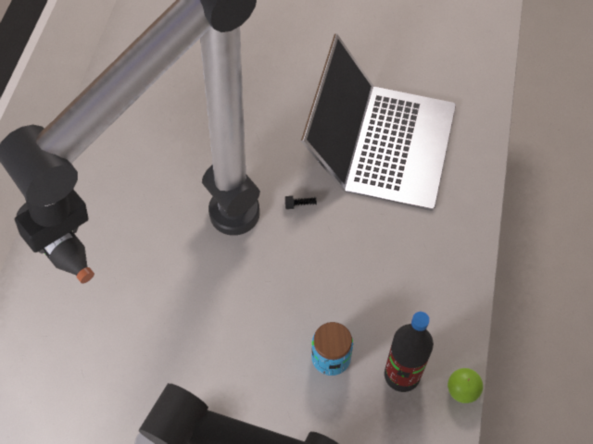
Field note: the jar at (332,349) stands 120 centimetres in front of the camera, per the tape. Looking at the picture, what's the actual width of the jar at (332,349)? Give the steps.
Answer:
Depth: about 120.0 cm (given)
Opposite edges: (311, 348), (352, 348)
Span in the image = 352 - 311 = 41 px
Focal length: about 810 px
Physical span = depth * span in the image / focal length = 120.0 * 41 / 810 = 6.1 cm
